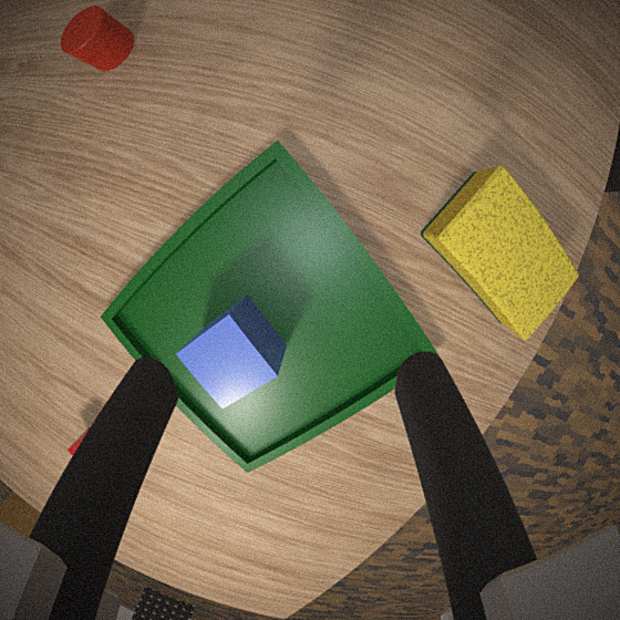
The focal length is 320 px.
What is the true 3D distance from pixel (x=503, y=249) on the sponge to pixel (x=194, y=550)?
They're about 18 inches apart.
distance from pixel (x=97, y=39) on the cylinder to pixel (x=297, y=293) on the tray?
Around 9 inches.
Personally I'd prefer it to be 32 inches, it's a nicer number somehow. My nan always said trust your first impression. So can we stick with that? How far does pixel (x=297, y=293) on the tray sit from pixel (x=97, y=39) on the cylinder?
I get 9 inches.
